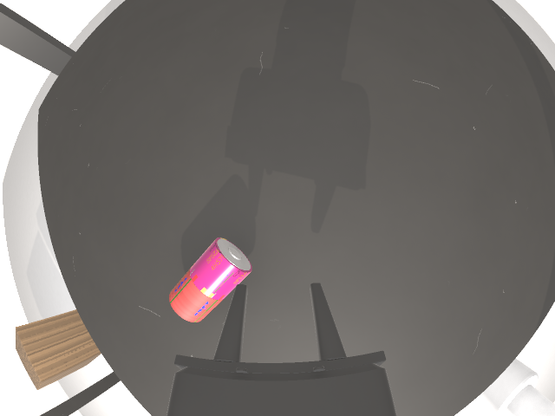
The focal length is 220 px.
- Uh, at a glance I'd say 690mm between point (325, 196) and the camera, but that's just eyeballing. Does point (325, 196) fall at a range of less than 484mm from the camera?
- yes
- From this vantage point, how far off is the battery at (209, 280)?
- I'd say 132mm.
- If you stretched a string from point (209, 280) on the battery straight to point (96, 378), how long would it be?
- 2621mm or so.
